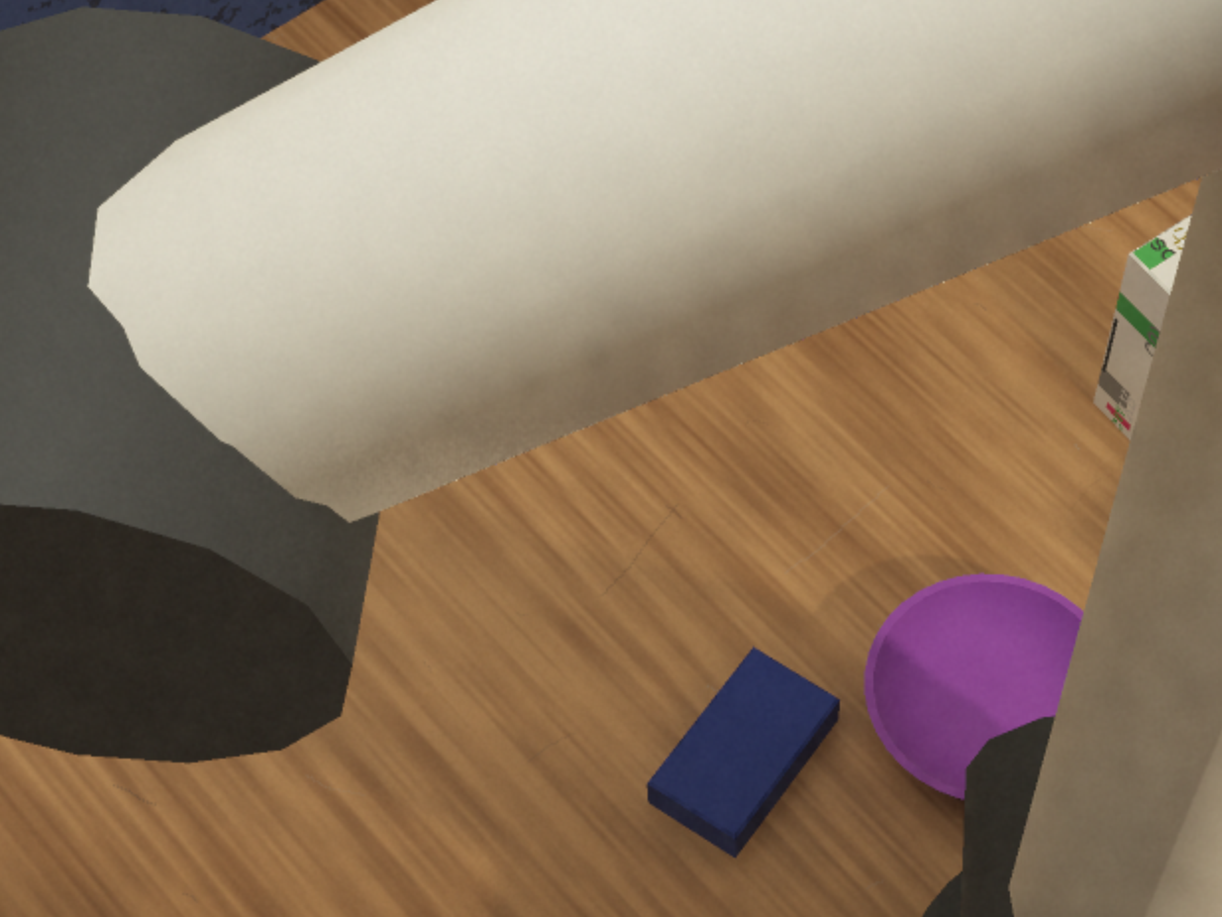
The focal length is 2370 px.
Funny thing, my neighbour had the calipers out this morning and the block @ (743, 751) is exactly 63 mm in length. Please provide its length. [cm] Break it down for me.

True span = 6.3 cm (as stated)
No estimate is needed, so the answer is 6.3 cm.
